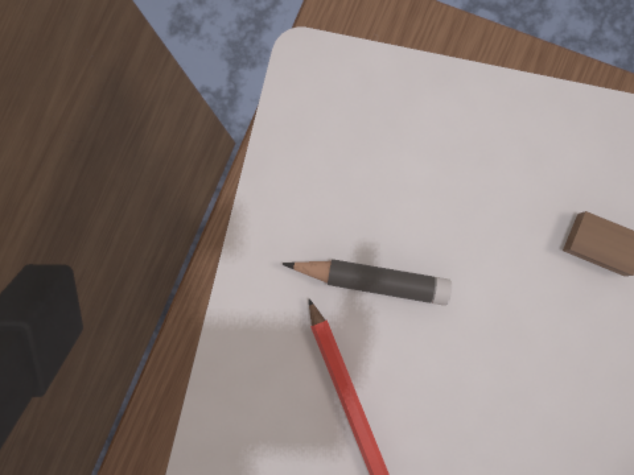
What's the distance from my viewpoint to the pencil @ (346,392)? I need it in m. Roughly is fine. 0.33 metres
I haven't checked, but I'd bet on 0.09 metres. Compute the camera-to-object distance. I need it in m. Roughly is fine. 0.33 metres
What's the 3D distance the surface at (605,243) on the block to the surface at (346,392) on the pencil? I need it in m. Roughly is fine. 0.16 metres
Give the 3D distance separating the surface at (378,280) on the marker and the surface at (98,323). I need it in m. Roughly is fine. 0.67 metres
